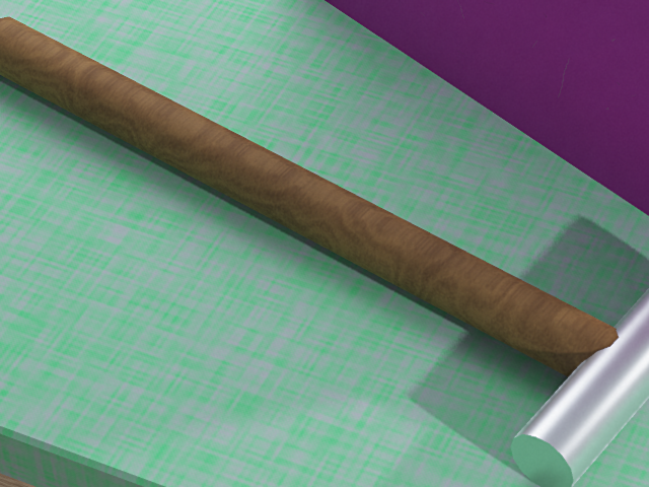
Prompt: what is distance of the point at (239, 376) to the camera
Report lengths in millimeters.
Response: 821 mm

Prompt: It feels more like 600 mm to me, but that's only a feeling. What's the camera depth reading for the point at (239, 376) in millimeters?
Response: 821 mm

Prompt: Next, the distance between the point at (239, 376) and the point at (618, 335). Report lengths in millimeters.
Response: 144 mm

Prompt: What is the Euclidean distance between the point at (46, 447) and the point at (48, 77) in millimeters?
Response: 186 mm

